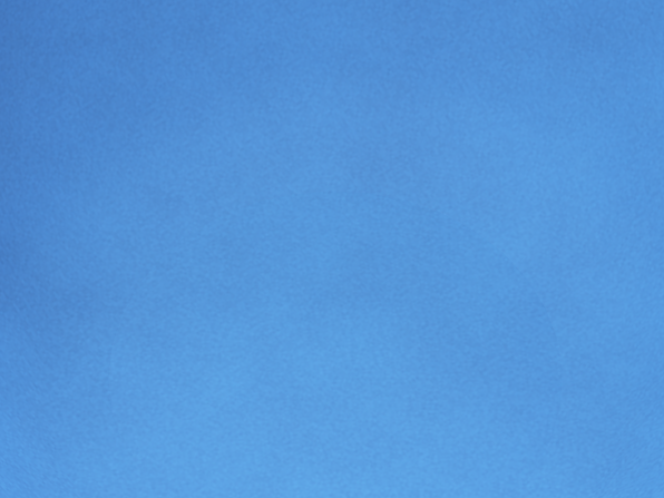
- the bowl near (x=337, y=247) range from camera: 90.9 centimeters.
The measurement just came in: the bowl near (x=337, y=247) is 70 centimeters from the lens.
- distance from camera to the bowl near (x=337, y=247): 70 centimeters.
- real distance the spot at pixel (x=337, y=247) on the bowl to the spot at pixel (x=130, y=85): 3.2 centimeters.
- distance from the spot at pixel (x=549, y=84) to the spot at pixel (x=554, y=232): 1.8 centimeters.
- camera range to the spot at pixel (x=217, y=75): 70.7 centimeters.
